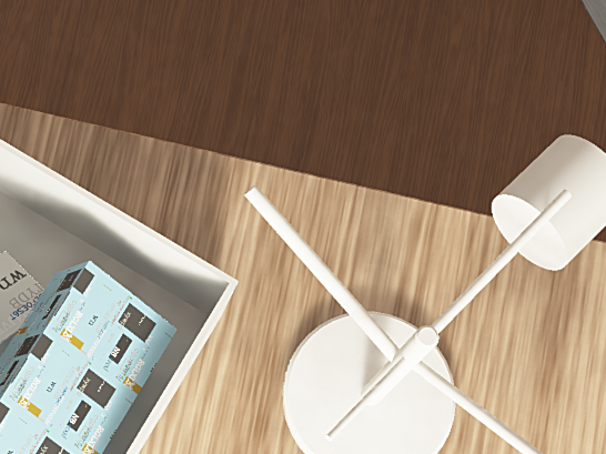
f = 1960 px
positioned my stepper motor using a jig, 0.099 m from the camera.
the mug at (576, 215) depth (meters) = 1.53
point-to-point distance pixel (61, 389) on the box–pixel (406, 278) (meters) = 0.34
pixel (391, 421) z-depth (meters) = 1.61
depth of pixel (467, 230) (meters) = 1.69
